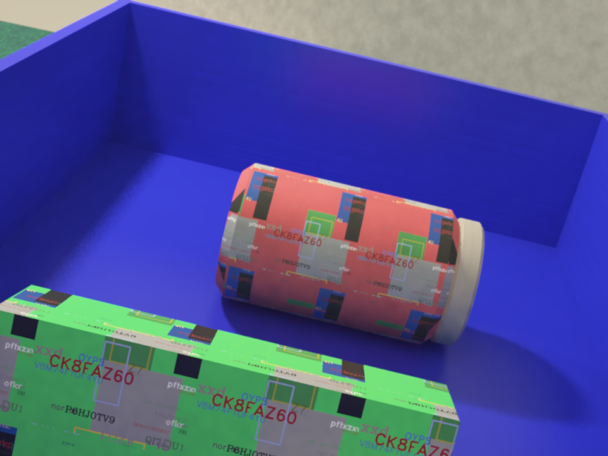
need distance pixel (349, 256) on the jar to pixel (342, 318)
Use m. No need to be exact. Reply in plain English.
About 0.04 metres, straight-line.

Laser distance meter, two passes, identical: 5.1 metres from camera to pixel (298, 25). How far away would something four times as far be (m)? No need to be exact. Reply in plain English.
That comes to 20.4 metres.

